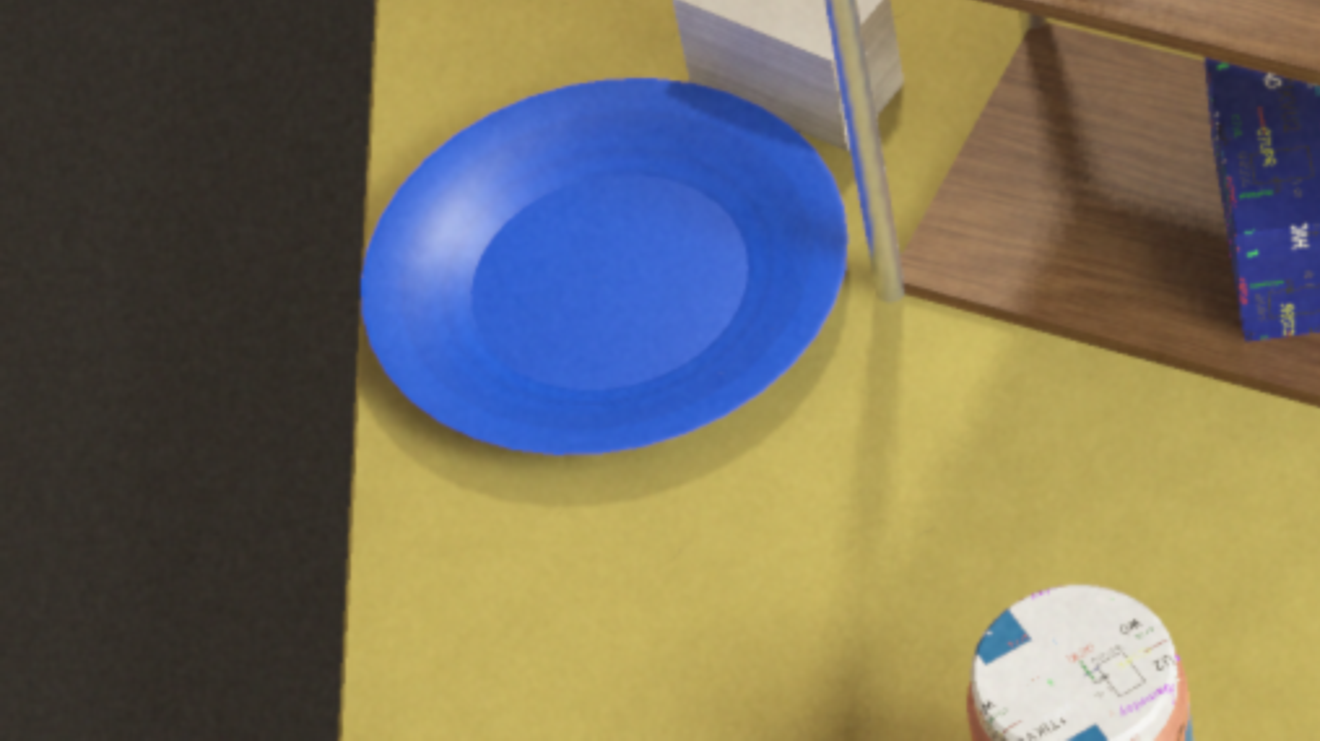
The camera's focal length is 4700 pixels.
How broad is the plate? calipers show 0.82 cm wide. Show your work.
0.82 cm can't be right, so I'll go by the picture.
Depth ≈ 203.1 cm
Endpoints: (367, 331), (841, 201)
Apparent span = √((841 - 367)² + (331 - 201)²) = 492 px
Real span = depth × apparent span / focal length = 203.1 × 492 / 4700 = 21.3 cm
